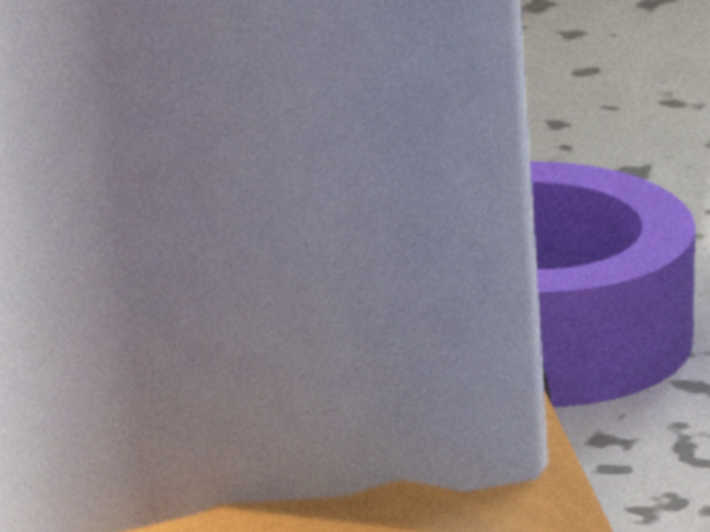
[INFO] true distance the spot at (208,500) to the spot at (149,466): 0.5 centimeters.
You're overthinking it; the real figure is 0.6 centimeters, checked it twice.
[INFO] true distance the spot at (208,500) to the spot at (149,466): 0.6 centimeters.
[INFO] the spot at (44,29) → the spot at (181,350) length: 3.1 centimeters.
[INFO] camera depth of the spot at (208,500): 60.6 centimeters.
